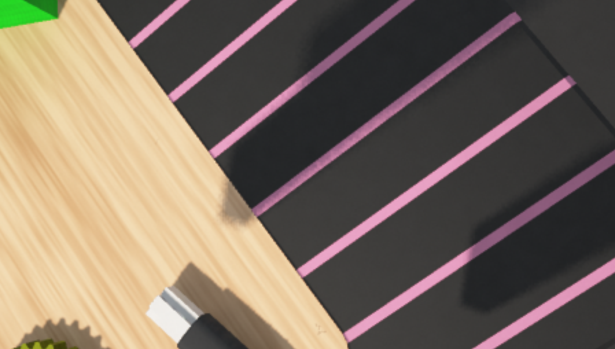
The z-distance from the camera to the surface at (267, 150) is 23.6 centimetres.
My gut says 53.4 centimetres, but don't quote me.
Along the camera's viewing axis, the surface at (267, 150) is 23.6 centimetres out.
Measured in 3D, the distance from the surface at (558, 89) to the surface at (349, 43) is 6.3 centimetres.
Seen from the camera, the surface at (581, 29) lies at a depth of 99.4 centimetres.
